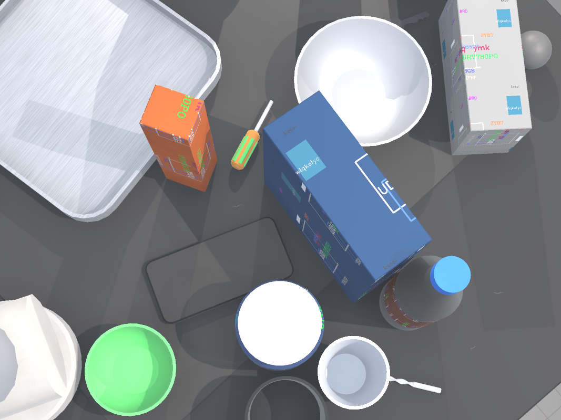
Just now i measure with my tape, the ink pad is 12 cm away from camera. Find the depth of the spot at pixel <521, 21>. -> 97.6 cm or so.
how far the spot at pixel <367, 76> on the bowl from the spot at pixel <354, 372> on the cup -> About 33.1 cm, straight-line.
